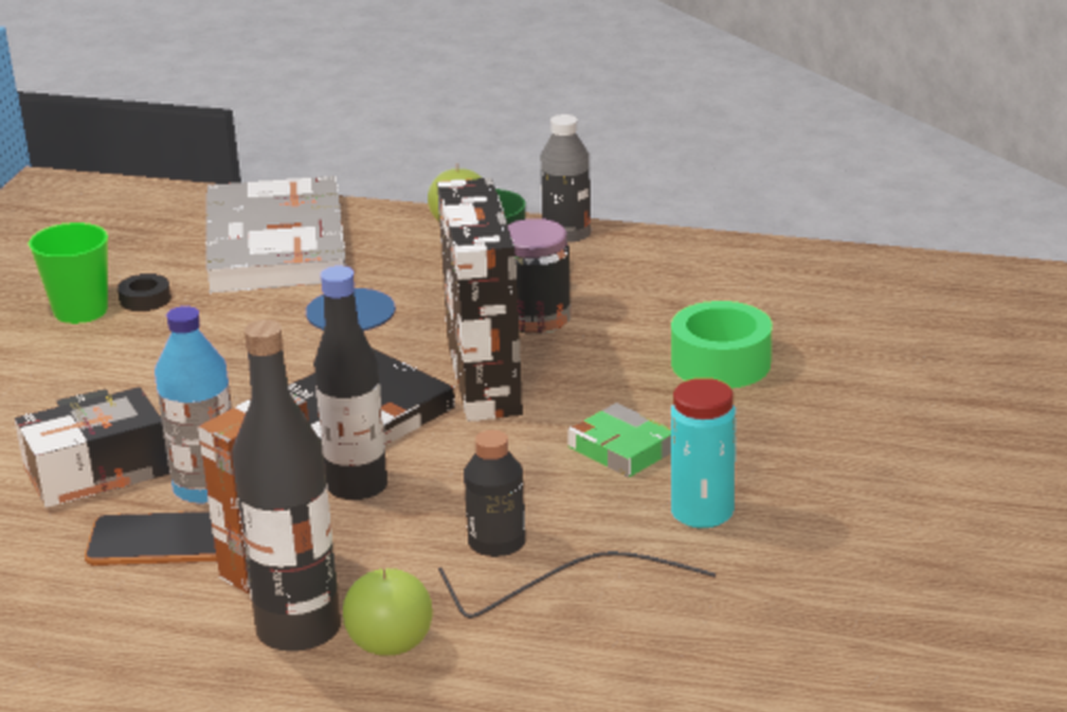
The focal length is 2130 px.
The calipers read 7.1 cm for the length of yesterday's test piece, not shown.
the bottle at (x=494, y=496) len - 12 cm
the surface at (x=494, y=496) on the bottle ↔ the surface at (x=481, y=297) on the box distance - 26 cm
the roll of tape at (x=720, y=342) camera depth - 224 cm
